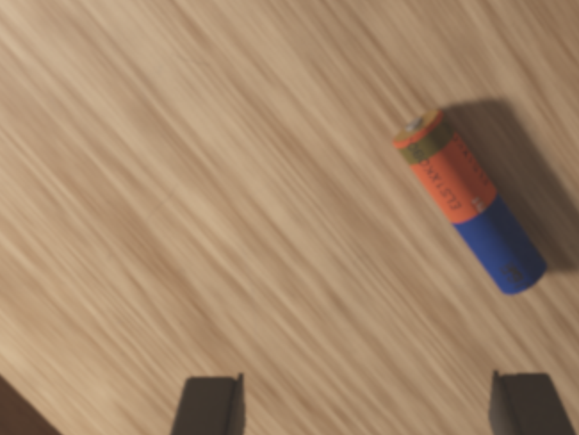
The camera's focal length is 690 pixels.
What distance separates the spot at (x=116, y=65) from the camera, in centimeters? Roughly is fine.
25 cm.
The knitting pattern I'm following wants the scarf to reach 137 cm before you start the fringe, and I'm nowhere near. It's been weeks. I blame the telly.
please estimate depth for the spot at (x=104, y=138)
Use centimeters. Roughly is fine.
27 cm.
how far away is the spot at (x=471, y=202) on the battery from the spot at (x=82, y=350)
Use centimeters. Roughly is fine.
21 cm.
